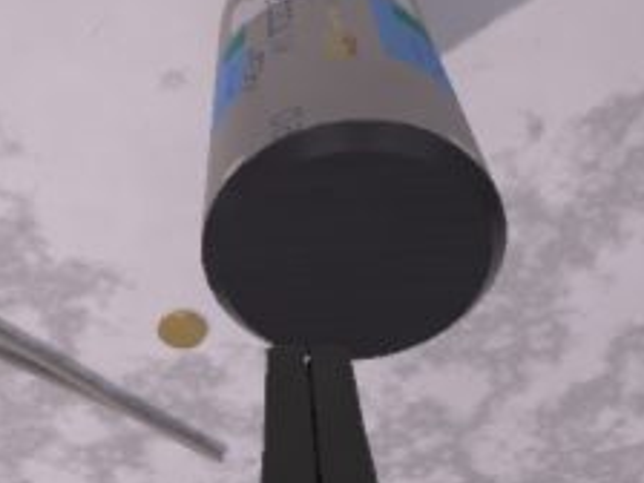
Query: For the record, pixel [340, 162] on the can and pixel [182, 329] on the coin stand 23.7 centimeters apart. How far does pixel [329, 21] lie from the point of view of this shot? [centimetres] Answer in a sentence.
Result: It's 22.1 centimetres away.
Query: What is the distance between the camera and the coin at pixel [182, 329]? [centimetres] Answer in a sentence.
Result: The camera is 39.6 centimetres from the coin at pixel [182, 329].
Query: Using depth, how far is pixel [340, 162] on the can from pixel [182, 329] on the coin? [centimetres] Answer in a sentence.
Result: No need to estimate: it's 23.7 centimetres.
